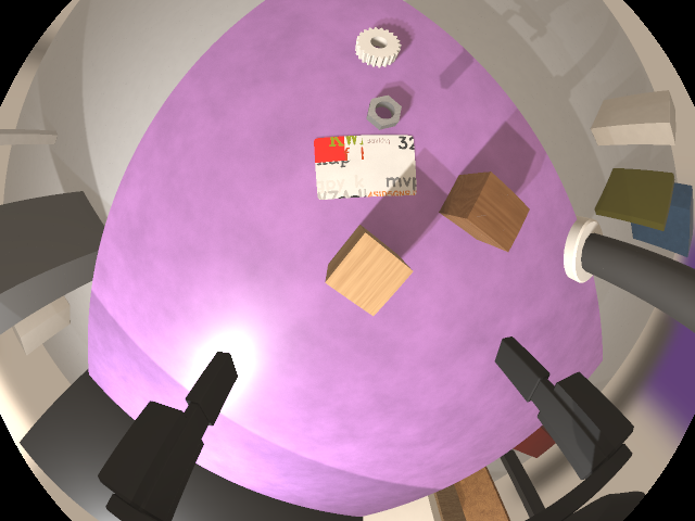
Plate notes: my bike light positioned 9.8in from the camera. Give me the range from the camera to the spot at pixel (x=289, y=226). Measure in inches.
7.9in
